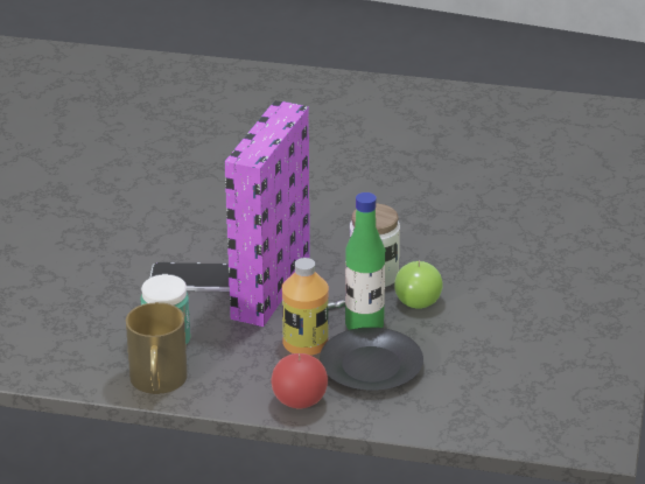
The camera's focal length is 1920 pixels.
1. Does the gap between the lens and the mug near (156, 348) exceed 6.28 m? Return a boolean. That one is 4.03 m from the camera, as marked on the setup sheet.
false
